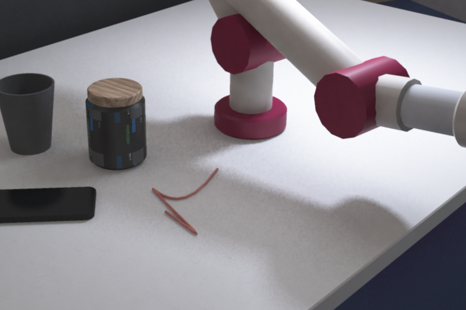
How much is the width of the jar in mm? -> 83 millimeters
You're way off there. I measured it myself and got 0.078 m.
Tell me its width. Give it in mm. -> 78 millimeters
